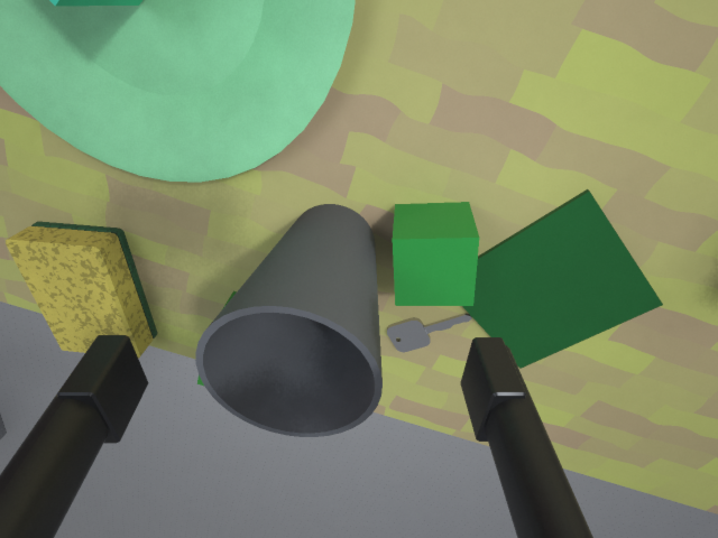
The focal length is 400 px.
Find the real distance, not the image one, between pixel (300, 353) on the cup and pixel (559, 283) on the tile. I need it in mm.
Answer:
roughly 164 mm
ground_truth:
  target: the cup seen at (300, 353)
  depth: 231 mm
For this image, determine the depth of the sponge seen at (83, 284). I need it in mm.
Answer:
roughly 280 mm
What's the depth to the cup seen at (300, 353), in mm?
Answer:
231 mm
